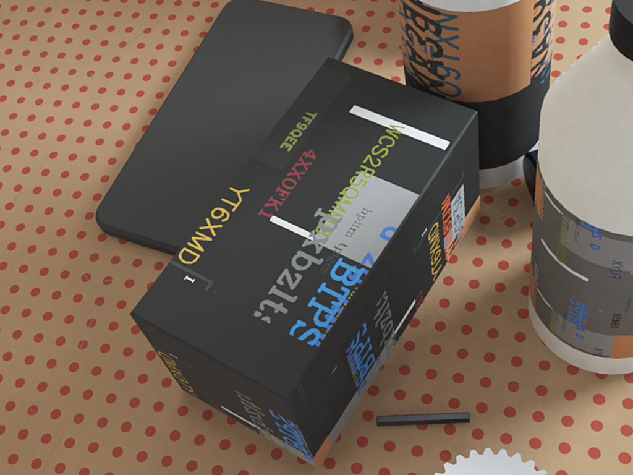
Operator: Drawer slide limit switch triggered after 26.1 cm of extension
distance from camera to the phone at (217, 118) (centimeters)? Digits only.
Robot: 47
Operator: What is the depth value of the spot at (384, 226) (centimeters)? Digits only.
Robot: 34.6
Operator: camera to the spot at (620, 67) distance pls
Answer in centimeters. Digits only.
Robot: 26.3
